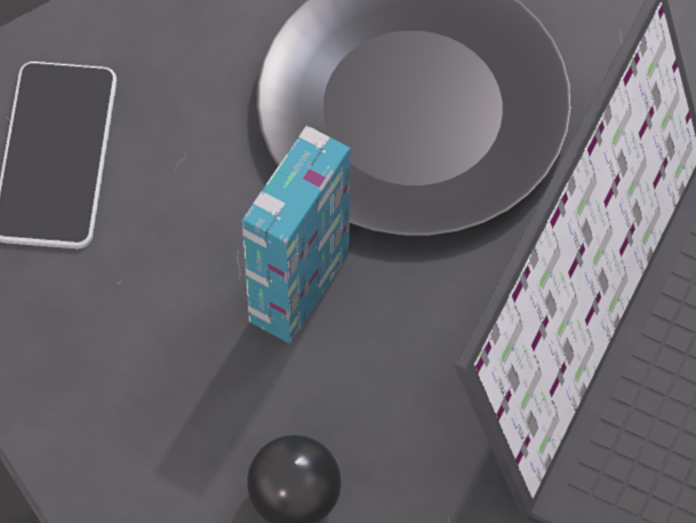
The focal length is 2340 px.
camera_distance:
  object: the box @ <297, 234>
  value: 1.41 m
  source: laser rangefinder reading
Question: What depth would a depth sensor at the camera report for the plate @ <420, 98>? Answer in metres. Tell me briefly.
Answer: Depth: 1.6 m.

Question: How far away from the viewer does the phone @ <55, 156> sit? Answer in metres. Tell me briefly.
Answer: 1.58 m.

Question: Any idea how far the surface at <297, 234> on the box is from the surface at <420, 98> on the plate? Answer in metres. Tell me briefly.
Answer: Straight line: 0.23 m.

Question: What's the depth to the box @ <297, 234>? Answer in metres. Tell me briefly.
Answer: Depth: 1.41 m.

